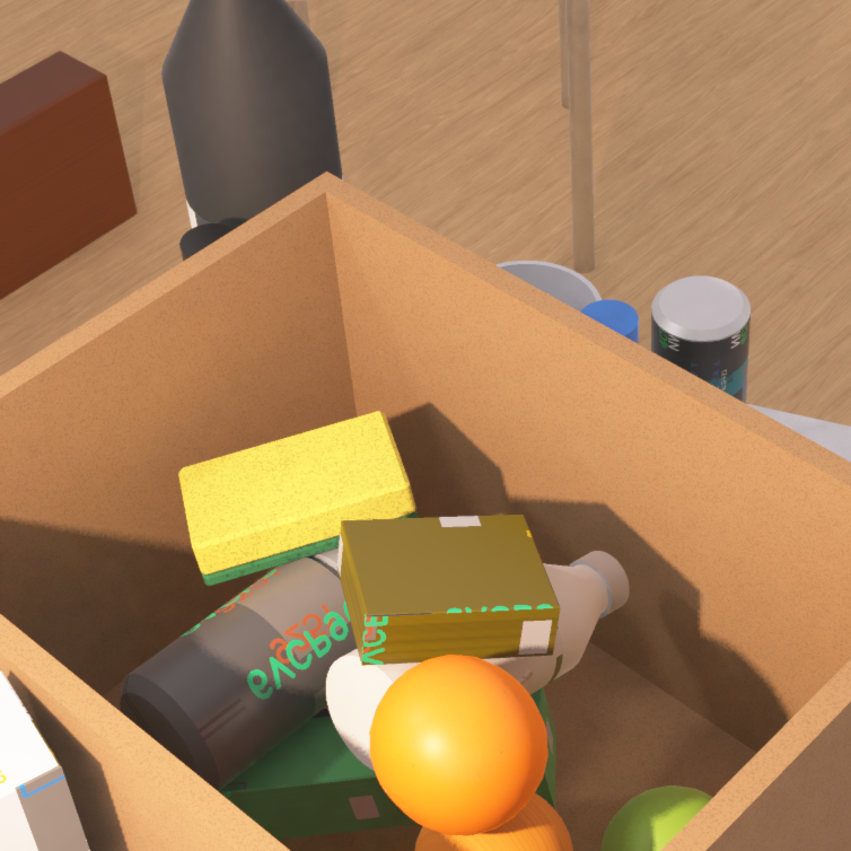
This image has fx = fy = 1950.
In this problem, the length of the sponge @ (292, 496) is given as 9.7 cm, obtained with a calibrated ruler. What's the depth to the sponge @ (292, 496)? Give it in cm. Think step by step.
Real size = 9.7 cm (your figure)
Endpoints: (189, 529), (402, 465)
Size in pixels = √((402 − 189)² + (529 − 465)²) = 222 px
Depth = focal length × real size / size in pixels = 1950 × 9.7 / 222 = 85.2 cm
